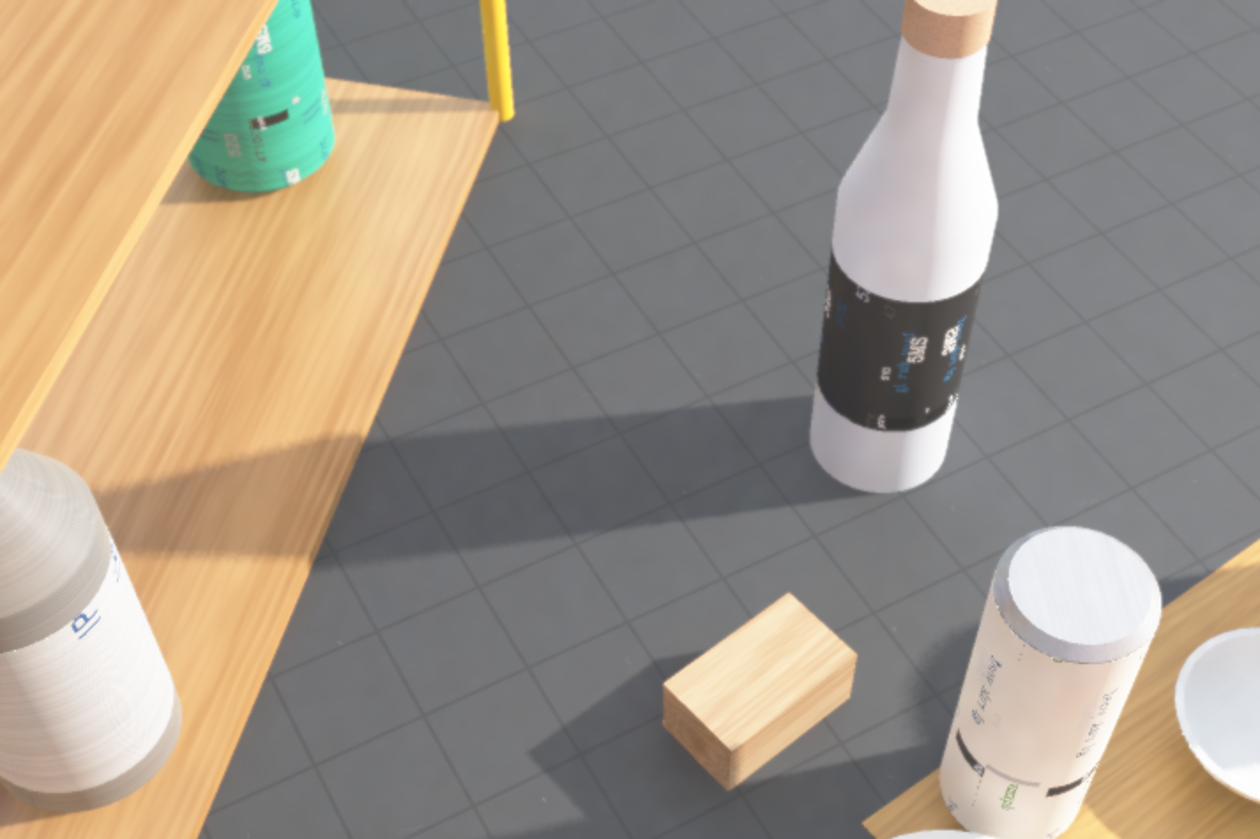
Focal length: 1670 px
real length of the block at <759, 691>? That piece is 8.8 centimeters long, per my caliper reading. The longest visible dimension of the block at <759, 691> is 8.8 centimeters.
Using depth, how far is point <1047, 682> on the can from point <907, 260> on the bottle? Measured in 3D, the distance from point <1047, 682> on the can to point <907, 260> on the bottle is 21.7 centimeters.
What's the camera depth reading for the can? The distance between the lens and the can is 65.8 centimeters.
